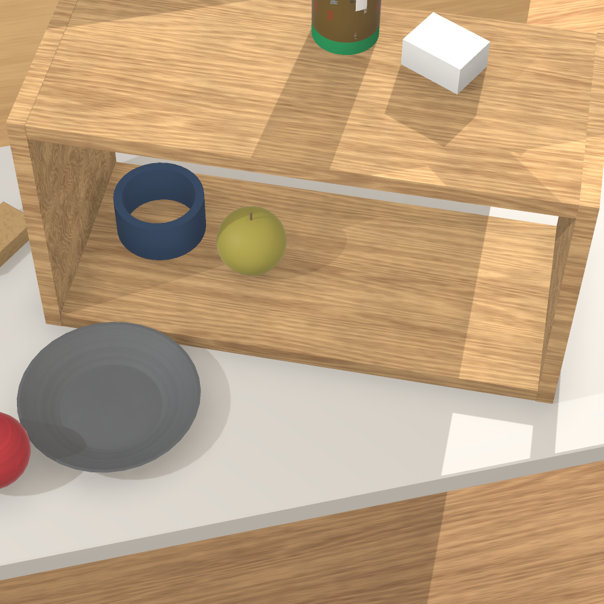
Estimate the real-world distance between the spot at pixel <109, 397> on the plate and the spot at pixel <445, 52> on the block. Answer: Approx. 0.47 m
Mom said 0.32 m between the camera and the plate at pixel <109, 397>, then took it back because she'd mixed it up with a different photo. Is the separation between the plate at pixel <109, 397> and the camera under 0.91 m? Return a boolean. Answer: False
